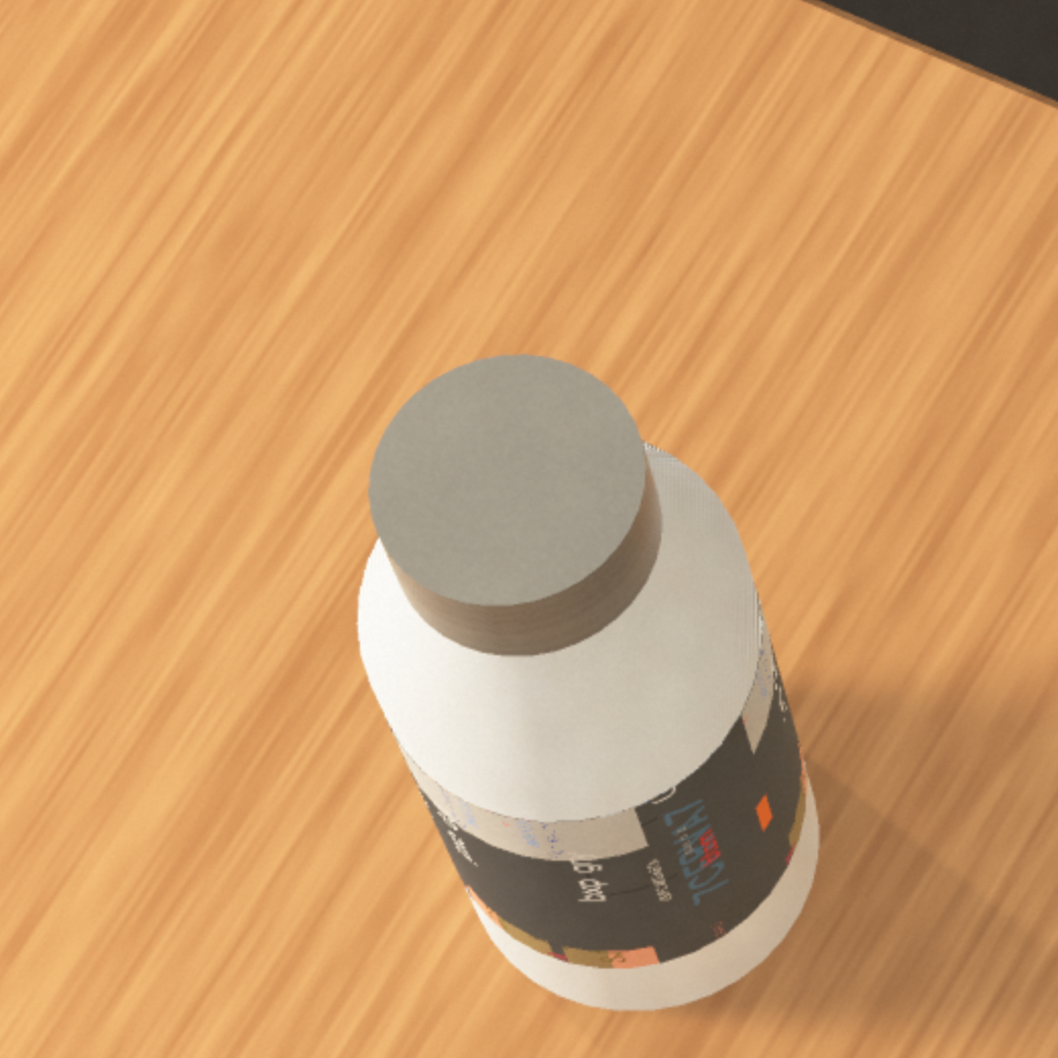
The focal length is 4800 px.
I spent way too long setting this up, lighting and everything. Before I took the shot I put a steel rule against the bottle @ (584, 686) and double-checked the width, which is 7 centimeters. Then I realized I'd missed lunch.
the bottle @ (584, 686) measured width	7 centimeters.
